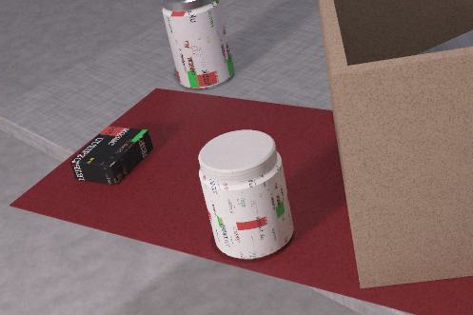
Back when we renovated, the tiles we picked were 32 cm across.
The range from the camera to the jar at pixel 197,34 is 109 cm.
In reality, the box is 10 cm wide.
